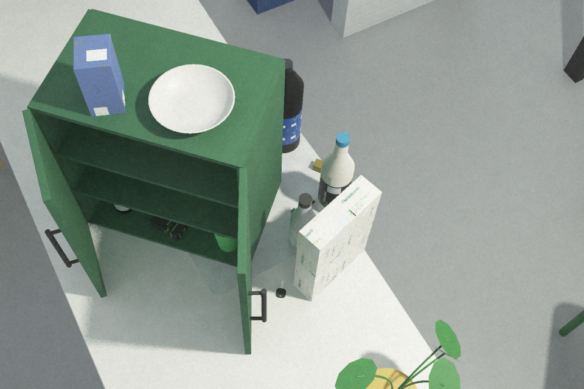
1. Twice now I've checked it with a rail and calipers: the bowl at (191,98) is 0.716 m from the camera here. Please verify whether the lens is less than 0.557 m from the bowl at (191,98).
no
